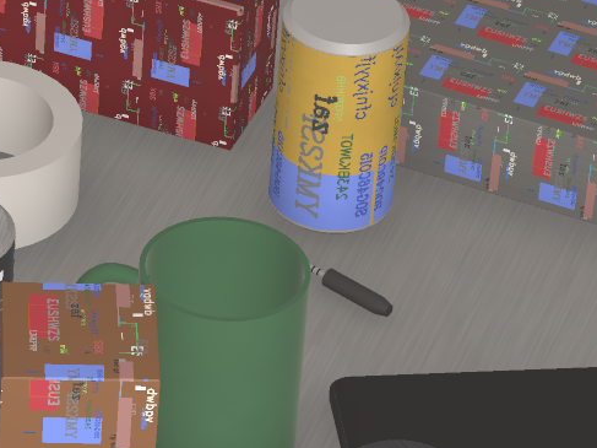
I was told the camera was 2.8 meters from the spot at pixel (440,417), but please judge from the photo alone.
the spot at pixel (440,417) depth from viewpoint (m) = 2.42
